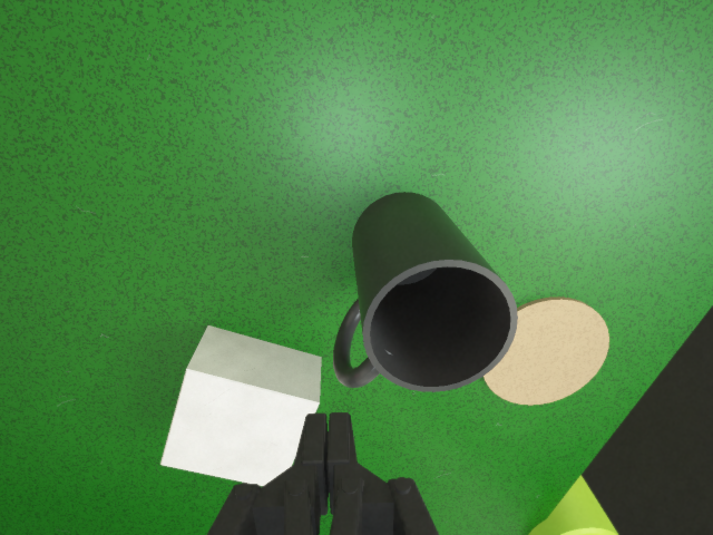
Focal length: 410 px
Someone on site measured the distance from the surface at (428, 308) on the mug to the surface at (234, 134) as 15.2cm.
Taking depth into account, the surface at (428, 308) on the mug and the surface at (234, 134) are 15.2cm apart.
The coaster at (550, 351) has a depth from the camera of 30.8cm.
